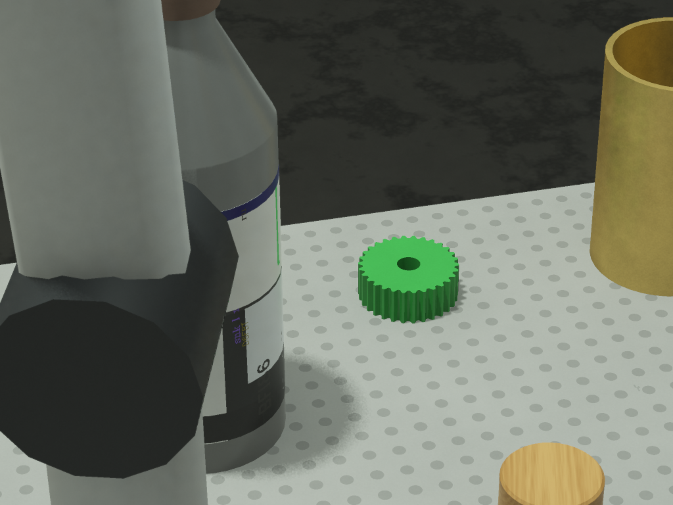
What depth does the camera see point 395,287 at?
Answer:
84.1 cm from the camera.
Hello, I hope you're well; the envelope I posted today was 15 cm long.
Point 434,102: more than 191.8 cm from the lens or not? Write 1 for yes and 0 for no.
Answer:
1
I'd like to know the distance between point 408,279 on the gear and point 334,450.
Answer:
Estimated: 10 cm.
